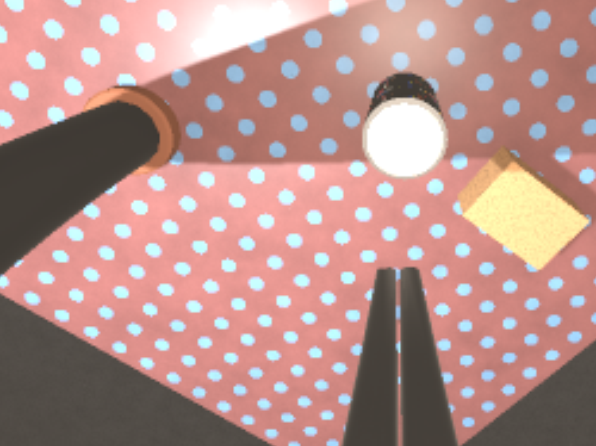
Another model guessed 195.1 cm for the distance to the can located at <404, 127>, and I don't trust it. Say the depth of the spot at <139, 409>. The camera is 173.8 cm from the spot at <139, 409>.
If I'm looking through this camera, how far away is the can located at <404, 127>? Its depth is about 32.3 cm.
